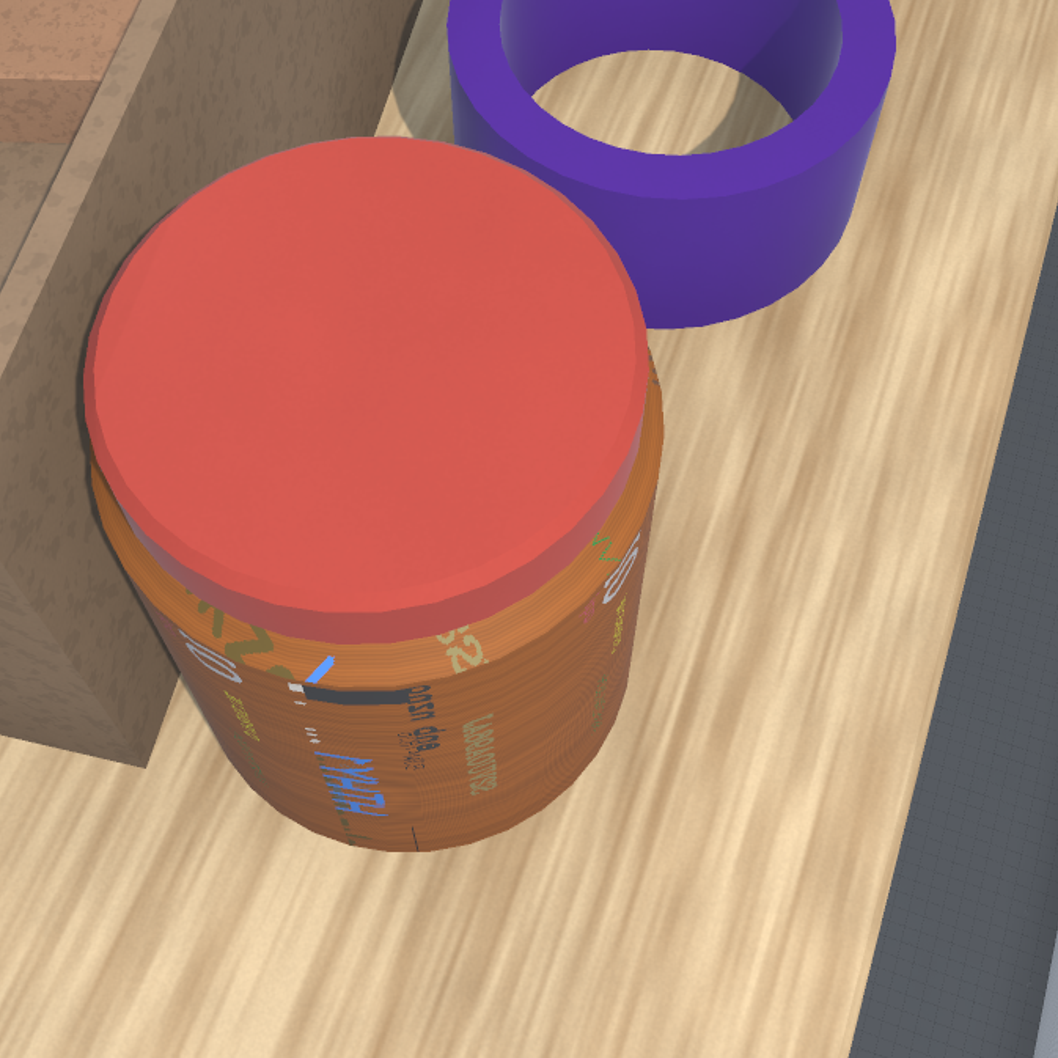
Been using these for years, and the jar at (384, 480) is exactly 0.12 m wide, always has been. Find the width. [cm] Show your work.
Actual span = 12.0 cm (as stated)
Answer: 12.0 cm
